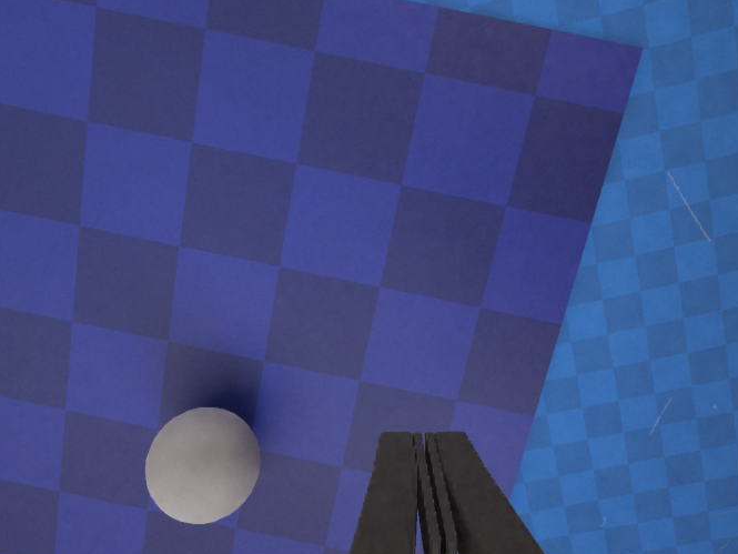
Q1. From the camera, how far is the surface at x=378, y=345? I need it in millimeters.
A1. The depth is 214 mm.

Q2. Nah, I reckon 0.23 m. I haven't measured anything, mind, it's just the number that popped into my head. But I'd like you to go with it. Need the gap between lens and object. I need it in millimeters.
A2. 214 mm, roughly.

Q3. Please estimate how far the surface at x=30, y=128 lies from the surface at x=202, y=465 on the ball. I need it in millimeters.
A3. Roughly 144 mm.

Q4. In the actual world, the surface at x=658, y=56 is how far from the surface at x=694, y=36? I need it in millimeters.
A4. ~13 mm

